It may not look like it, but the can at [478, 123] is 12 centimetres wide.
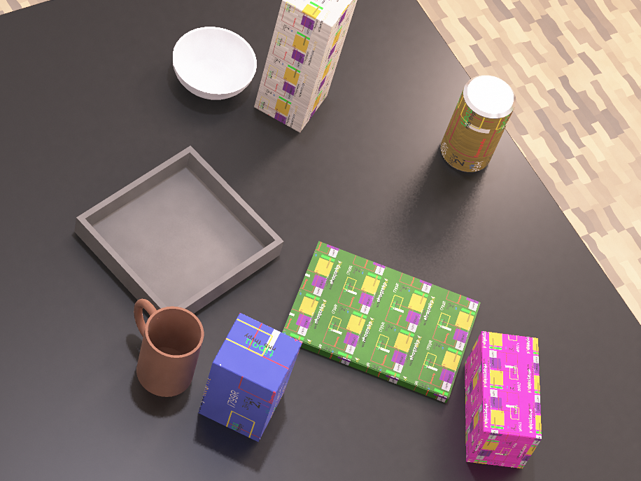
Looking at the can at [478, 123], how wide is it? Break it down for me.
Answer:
Physical span ≈ 12.0 cm, as given
No estimate is needed, so the answer is 12.0 cm.
